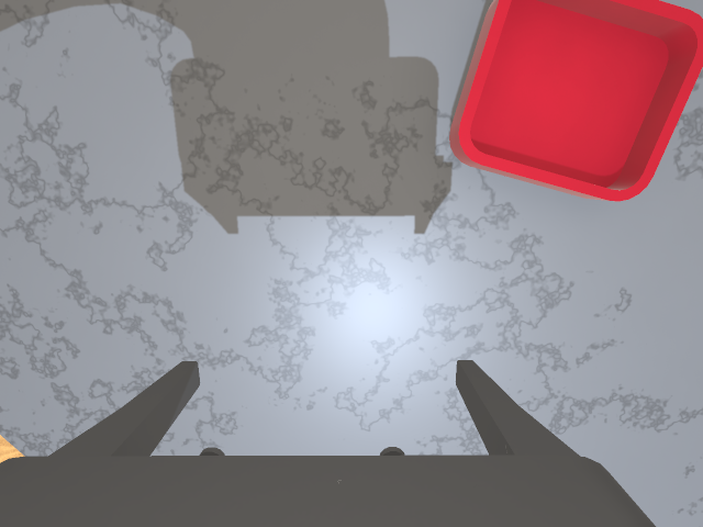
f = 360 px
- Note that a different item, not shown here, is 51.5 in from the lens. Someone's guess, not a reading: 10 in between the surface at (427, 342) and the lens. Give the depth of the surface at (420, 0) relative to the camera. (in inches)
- Approximately 7.5 in.
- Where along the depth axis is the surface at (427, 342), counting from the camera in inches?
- Approximately 9.2 in.
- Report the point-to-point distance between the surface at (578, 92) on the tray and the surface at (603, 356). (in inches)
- Approximately 6.5 in.
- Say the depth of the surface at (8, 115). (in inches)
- Approximately 8.1 in.
